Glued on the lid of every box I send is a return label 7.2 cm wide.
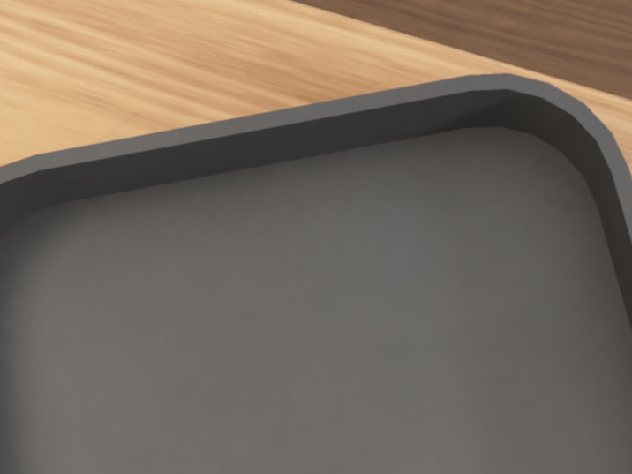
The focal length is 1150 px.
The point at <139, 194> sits 40.6 cm from the camera.
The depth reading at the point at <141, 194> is 40.6 cm.
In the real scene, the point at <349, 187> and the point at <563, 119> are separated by 7.7 cm, point to point.
